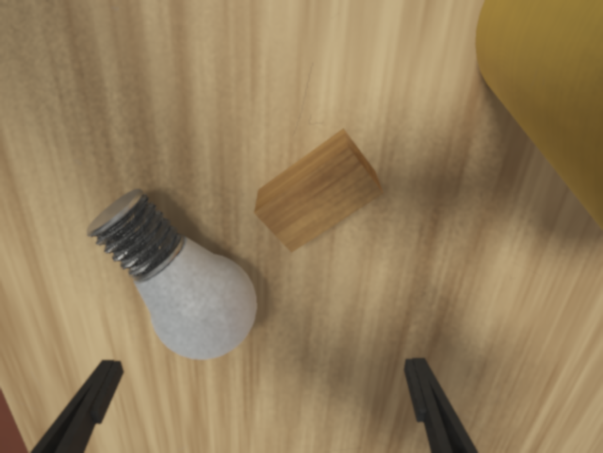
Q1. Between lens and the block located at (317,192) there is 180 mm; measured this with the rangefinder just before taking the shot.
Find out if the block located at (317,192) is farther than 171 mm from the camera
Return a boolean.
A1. True

